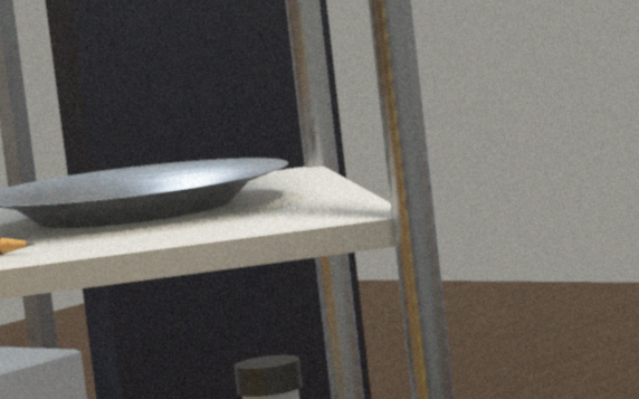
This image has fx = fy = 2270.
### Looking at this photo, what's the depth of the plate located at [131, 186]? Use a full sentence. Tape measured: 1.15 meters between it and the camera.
The distance from the camera to the plate located at [131, 186] is 1.15 meters.

